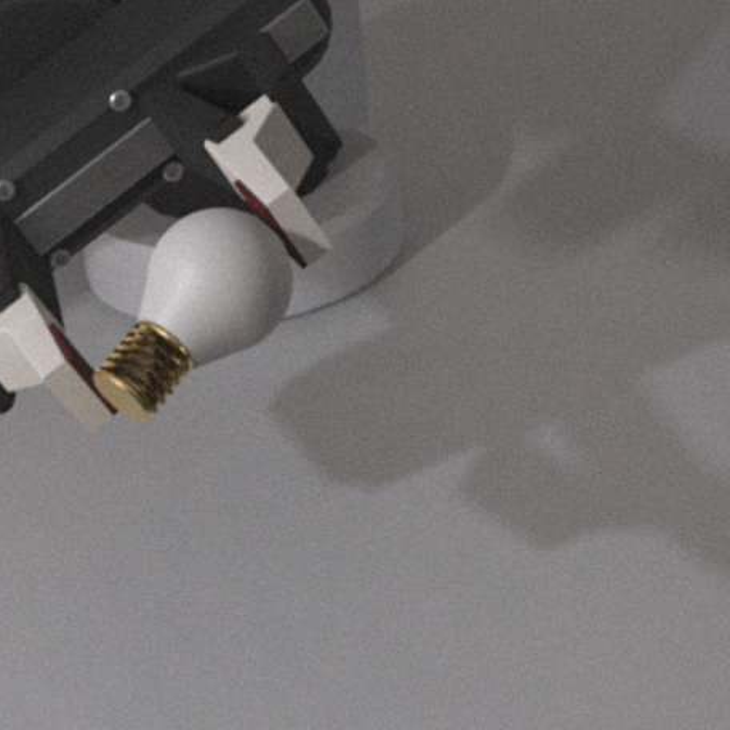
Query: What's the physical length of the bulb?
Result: I'd put the bulb at 41 mm.
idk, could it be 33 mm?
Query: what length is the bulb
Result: I make the bulb about 41 mm.
